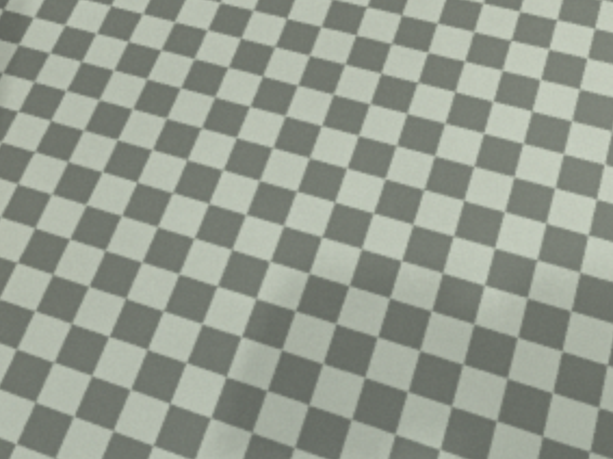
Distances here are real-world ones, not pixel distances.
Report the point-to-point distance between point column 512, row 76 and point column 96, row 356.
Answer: Looks like 12.1 cm.
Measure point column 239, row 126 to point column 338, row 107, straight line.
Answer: I'd say 2.5 cm.
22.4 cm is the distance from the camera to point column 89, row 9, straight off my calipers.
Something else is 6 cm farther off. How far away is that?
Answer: It works out to 28.4 cm.
